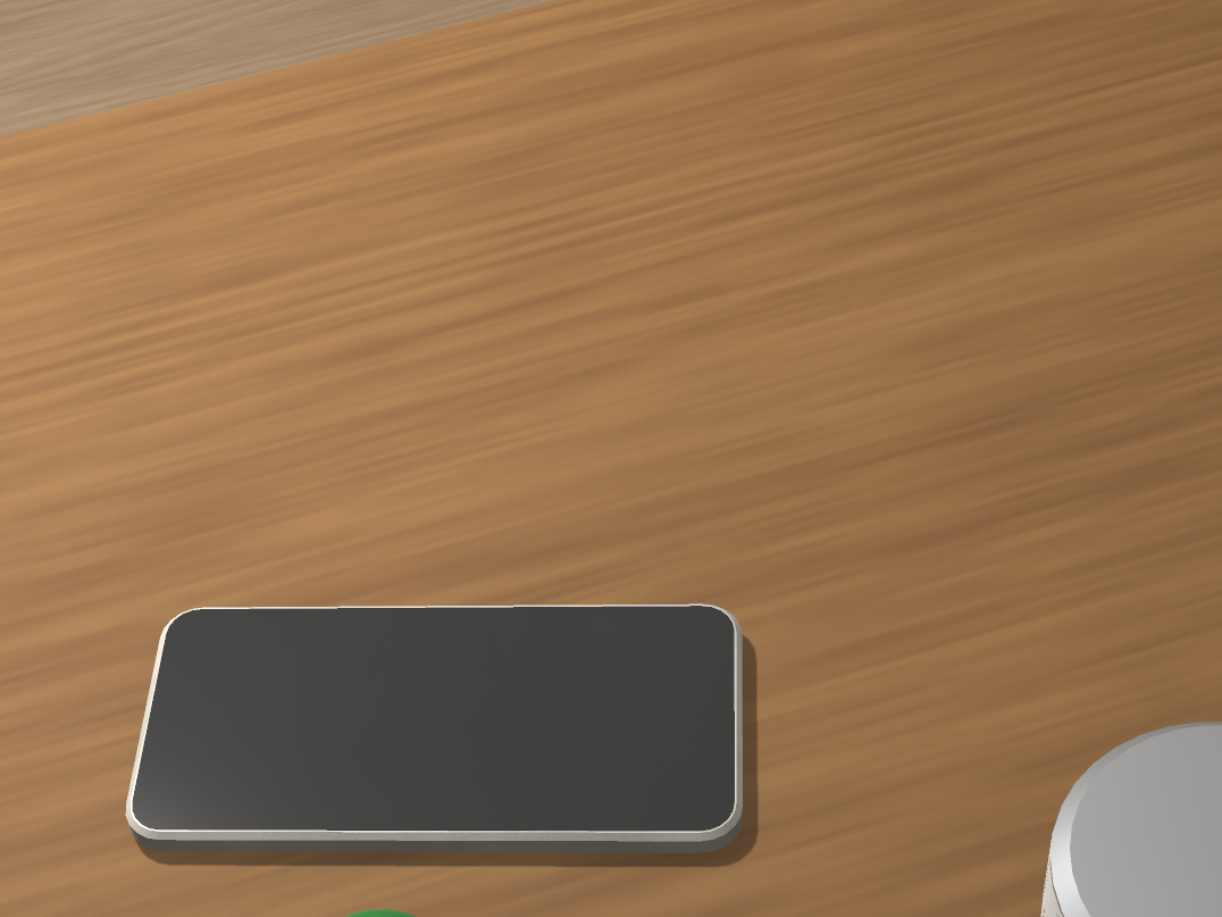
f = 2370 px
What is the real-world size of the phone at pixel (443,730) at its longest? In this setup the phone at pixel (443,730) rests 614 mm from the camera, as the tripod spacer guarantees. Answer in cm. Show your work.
Depth = 61.4 cm (from the question)
Endpoints: (142, 728), (742, 728)
Size in the image = 742 - 142 = 600 px
Physical size = depth * size in the image / focal length = 61.4 * 600 / 2370 = 15.5 cm
